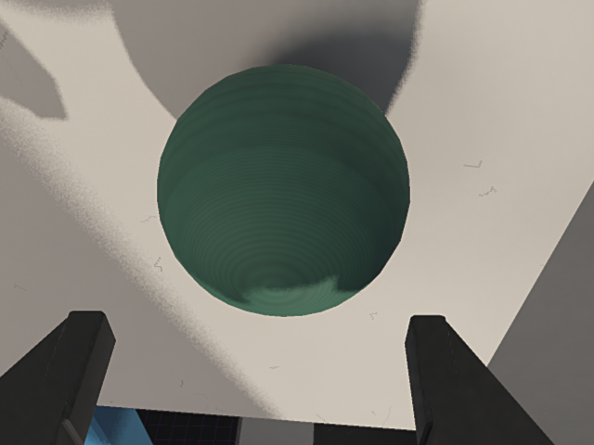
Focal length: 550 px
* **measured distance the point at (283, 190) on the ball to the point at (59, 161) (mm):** 80
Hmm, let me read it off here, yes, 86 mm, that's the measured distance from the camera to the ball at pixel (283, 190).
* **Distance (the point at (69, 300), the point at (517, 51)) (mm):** 150
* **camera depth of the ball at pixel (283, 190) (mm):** 86
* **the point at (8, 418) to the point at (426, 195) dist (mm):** 102
